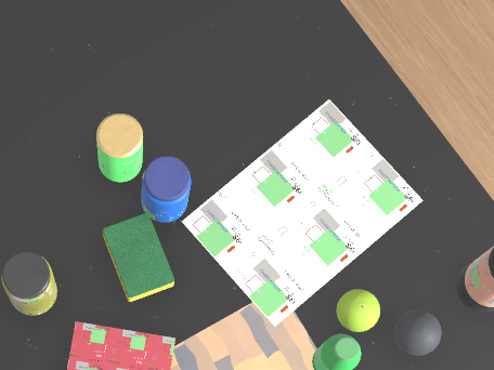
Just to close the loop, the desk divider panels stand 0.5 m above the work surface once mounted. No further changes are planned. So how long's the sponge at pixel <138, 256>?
Around 0.12 m long.
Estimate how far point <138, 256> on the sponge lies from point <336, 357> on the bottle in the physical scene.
Approximately 0.32 m.
